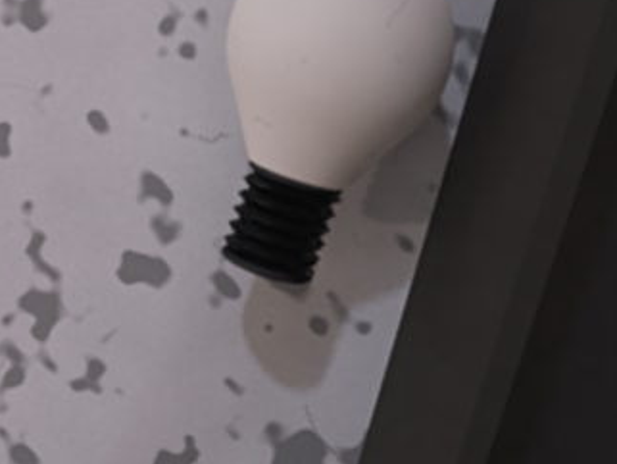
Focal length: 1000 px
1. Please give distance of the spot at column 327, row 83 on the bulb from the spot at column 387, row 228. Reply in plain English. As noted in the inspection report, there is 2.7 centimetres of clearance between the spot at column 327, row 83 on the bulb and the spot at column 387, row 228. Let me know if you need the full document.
The stated value is 2.7 centimetres.
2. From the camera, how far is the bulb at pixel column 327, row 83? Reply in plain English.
8.2 centimetres from the camera.
